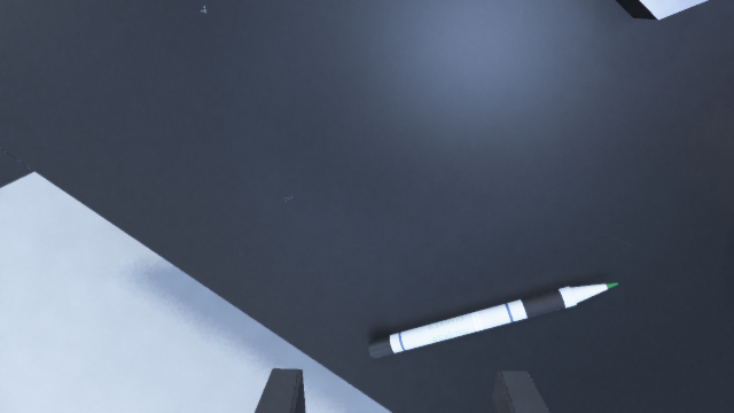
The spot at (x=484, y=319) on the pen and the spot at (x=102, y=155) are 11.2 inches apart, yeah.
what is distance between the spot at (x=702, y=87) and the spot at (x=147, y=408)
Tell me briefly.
Straight line: 25.6 inches.
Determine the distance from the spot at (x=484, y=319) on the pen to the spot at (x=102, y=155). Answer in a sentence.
It comes to 11.2 inches.
